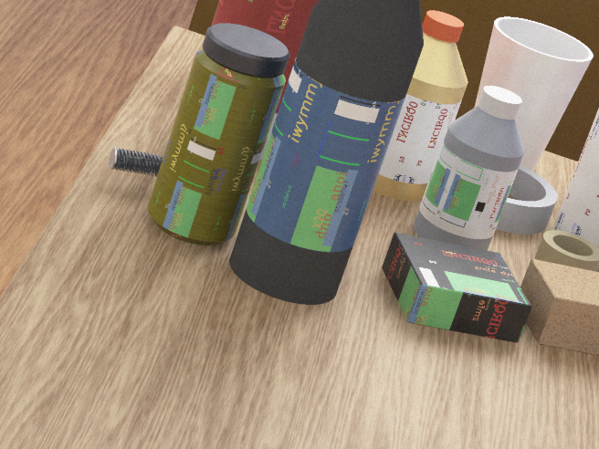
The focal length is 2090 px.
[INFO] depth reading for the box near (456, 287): 1.41 metres
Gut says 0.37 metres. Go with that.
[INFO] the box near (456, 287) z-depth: 1.41 metres
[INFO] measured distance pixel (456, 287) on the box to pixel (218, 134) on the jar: 0.19 metres
